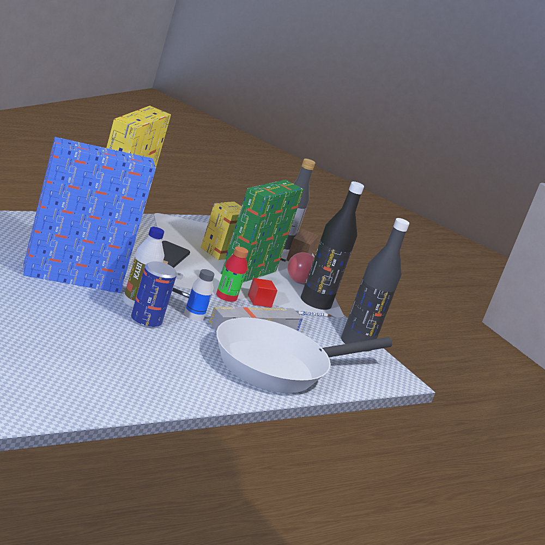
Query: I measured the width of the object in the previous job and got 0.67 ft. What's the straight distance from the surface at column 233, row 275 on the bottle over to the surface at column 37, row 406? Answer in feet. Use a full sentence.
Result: The vector from the surface at column 233, row 275 on the bottle to the surface at column 37, row 406 has a length of 2 ft.
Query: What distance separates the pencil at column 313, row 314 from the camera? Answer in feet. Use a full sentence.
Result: Relative to the camera, the pencil at column 313, row 314 sits at a depth of 9 ft.
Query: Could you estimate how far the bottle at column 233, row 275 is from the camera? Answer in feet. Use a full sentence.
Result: The range from the camera to the bottle at column 233, row 275 is 9 ft.
